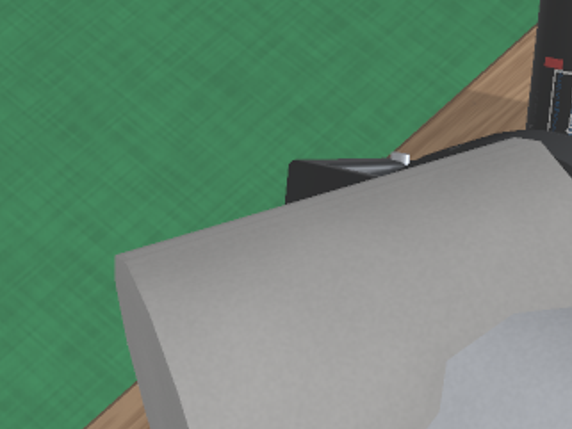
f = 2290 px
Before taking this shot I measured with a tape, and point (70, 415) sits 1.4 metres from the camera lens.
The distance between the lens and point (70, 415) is 1.4 metres.
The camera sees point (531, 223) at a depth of 0.253 metres.
